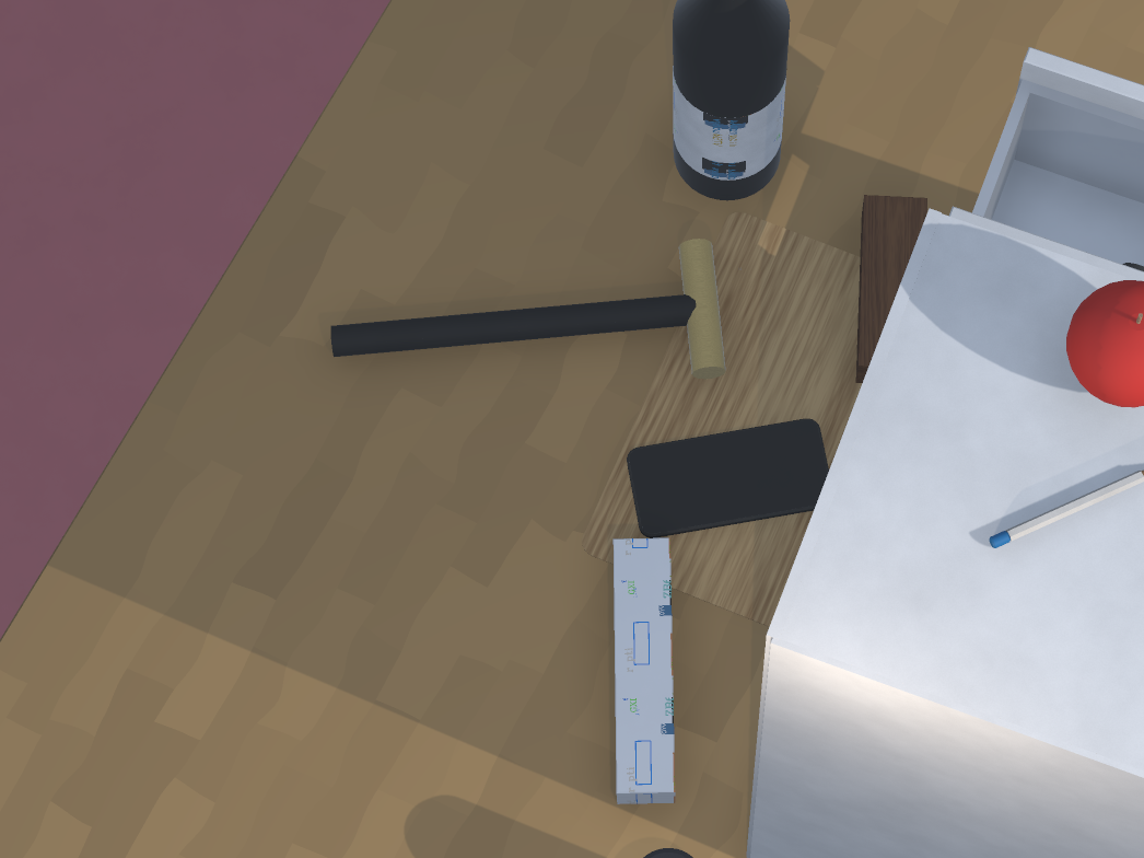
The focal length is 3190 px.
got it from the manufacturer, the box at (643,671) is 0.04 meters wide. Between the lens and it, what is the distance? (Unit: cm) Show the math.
Actual span = 4.0 cm (your figure)
Opposite edges: (614, 671), (671, 670)
Apparent span = sqrt((671 - 614)**2 + (671 - 670)**2) = 57 px
Distance from the camera = focal length * actual span / apparent span = 3190 * 4.0 / 57 = 223.9 cm
